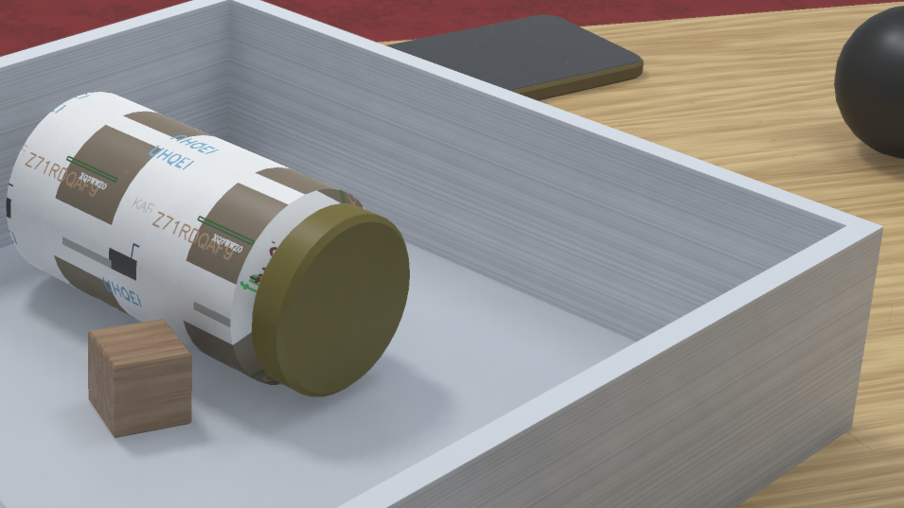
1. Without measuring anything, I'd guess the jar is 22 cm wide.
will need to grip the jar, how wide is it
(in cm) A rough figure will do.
6 cm
